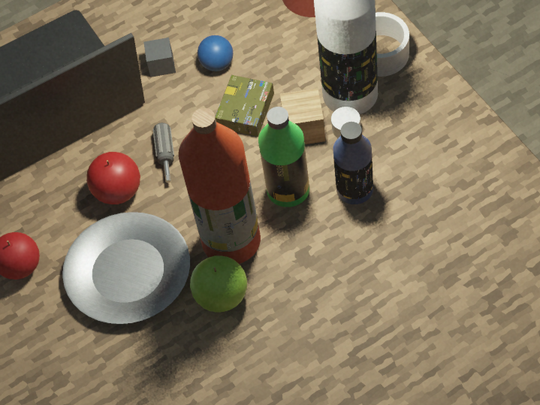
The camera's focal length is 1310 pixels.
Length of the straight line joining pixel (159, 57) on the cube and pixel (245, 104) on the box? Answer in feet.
0.5 ft
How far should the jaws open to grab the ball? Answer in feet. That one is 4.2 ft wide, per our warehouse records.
Roughly 0.2 ft. The 4.2 ft figure must have the wrong number or unit.
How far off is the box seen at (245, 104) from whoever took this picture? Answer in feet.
6.7 ft
